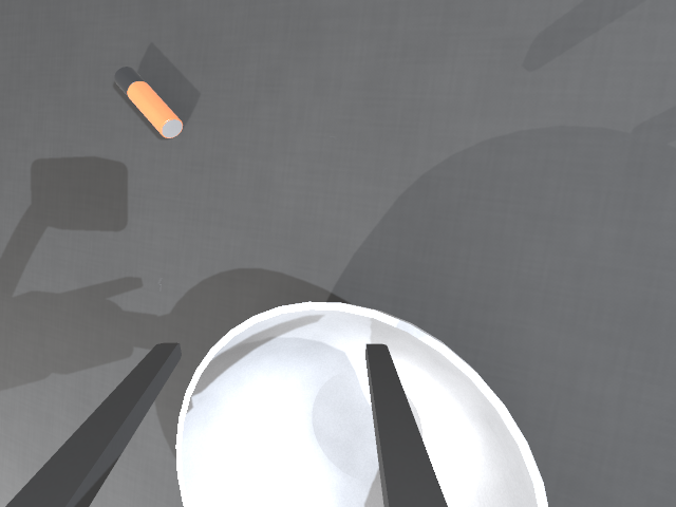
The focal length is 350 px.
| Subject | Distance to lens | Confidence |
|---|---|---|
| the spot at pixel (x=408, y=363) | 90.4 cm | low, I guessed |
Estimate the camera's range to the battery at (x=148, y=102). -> 20.7 cm
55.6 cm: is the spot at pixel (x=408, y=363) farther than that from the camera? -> No
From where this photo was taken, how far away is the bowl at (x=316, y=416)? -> 19.3 cm
